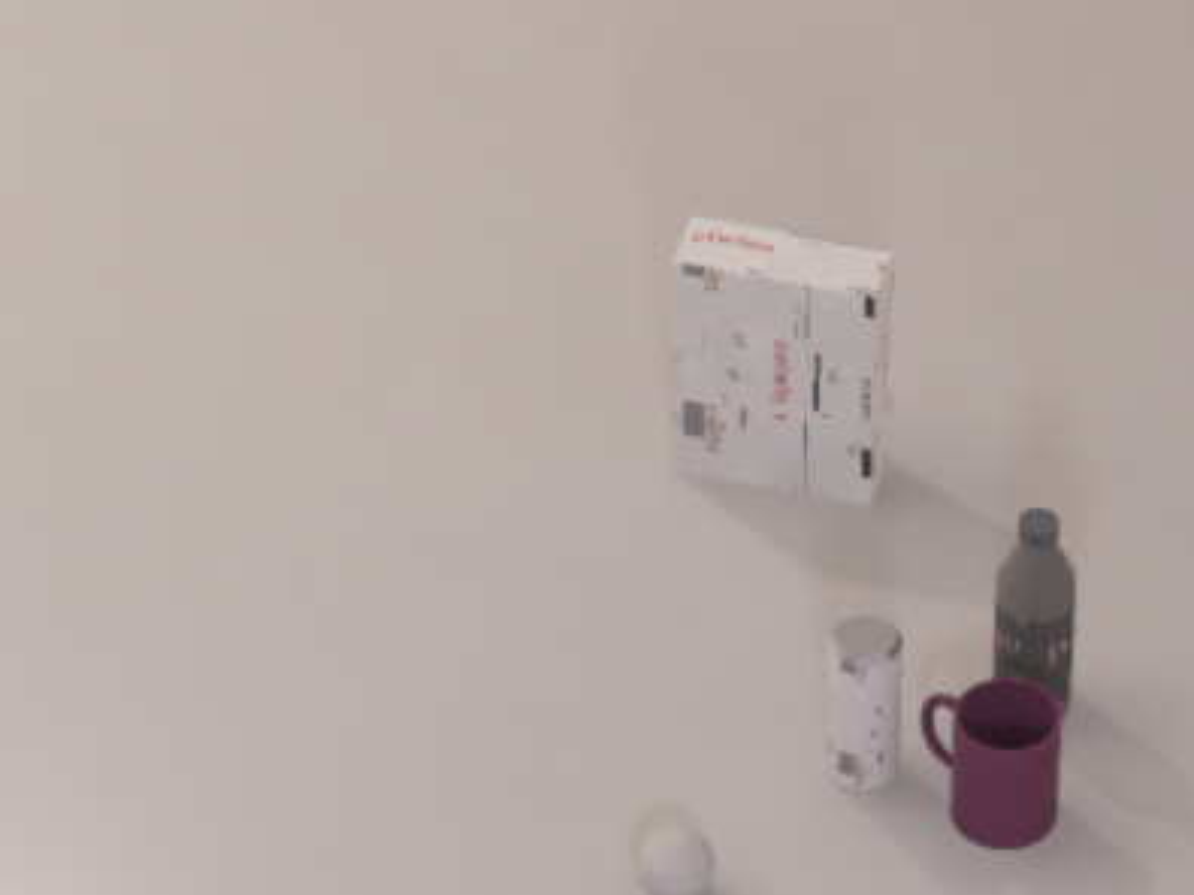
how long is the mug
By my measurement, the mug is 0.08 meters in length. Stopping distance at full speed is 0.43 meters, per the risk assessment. 0.08 meters.
